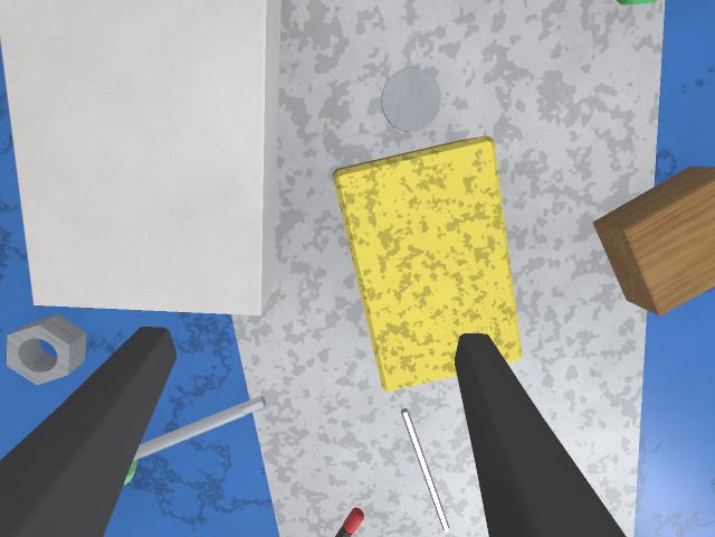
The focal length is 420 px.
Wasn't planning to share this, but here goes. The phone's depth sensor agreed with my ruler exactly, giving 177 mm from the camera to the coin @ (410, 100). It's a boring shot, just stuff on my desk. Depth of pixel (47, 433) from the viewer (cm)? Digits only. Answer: 7.3
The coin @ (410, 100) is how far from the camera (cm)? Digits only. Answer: 17.7
